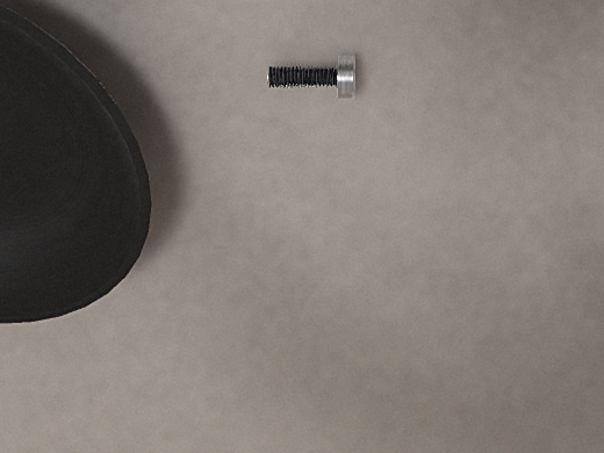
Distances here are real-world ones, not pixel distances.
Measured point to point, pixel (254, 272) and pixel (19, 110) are 9.1cm apart.
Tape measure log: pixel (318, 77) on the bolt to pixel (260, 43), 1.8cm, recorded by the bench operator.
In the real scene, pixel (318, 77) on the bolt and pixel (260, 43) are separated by 1.8cm, point to point.
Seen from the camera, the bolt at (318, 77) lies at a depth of 18.7cm.
